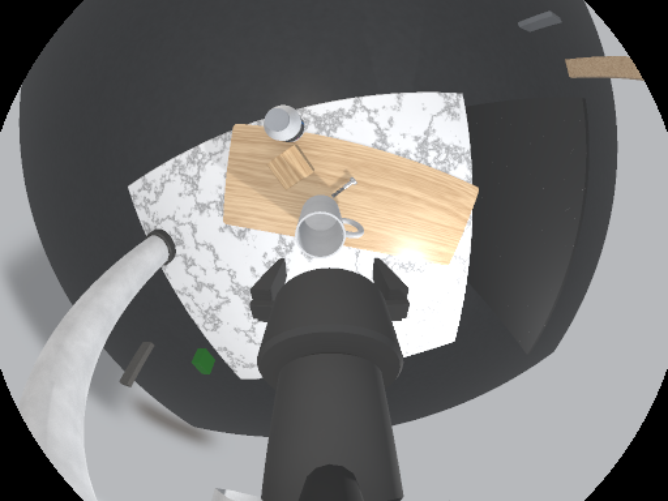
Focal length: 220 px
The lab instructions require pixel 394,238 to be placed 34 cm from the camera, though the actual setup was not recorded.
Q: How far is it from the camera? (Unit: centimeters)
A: 44.7 cm.
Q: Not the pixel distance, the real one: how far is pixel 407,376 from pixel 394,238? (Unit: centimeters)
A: 250.5 cm.
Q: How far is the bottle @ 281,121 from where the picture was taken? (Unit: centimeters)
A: 23.3 cm.
